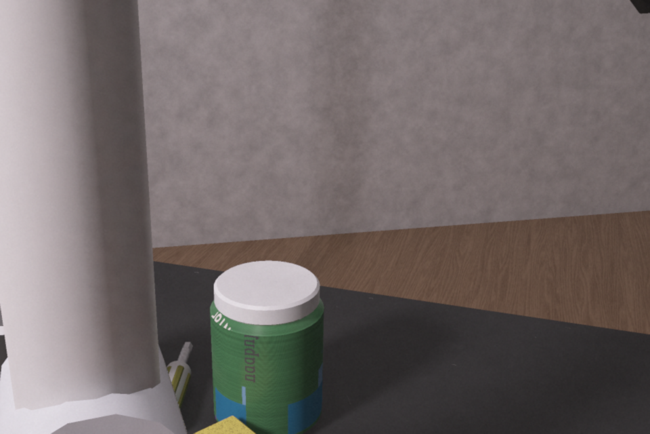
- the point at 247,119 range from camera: 2973 mm
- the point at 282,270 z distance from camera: 591 mm
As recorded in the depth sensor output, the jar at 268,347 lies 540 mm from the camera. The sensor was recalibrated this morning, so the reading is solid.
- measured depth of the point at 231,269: 584 mm
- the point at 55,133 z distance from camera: 261 mm
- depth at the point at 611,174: 3389 mm
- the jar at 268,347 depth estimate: 540 mm
